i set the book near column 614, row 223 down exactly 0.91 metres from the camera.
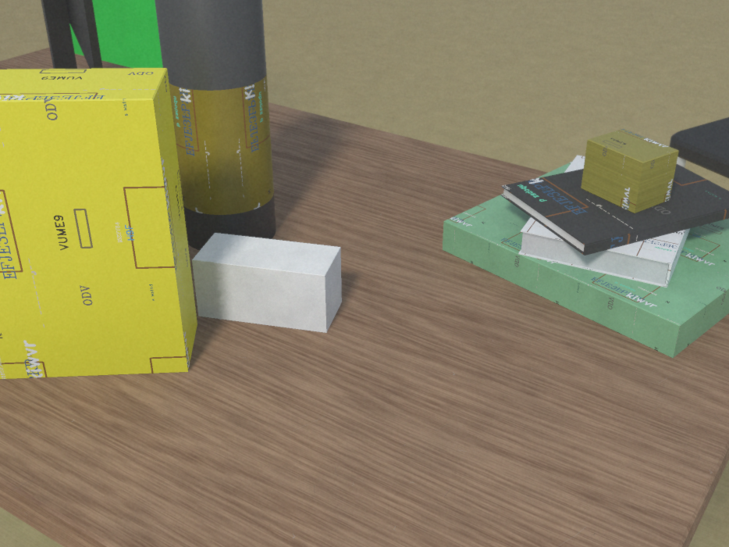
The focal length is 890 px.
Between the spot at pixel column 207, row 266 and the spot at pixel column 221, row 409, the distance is 0.159 metres.
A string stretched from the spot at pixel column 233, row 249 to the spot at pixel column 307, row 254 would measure 0.074 metres.
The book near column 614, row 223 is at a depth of 0.91 metres.
